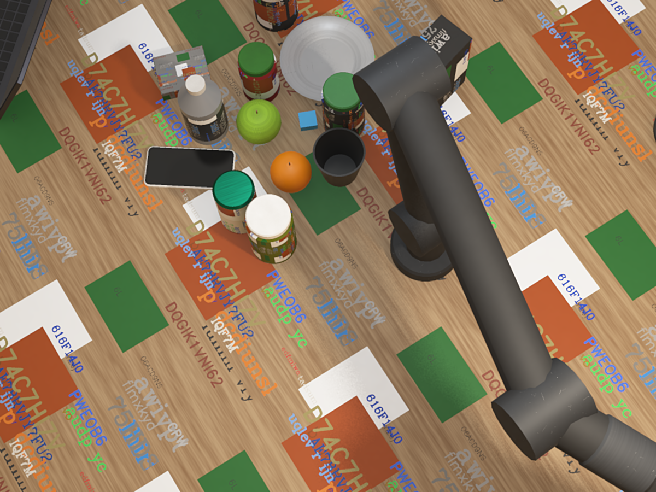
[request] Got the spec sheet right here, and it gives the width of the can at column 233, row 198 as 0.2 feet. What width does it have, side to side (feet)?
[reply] 0.2 feet
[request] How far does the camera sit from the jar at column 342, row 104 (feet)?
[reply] 5.8 feet
